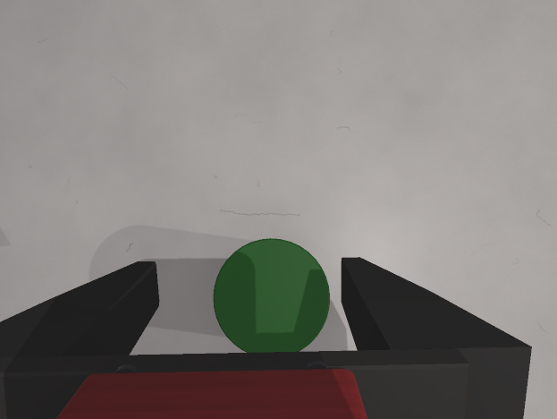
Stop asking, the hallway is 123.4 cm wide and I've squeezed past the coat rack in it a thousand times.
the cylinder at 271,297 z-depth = 19.9 cm.
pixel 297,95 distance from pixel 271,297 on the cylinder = 12.8 cm.
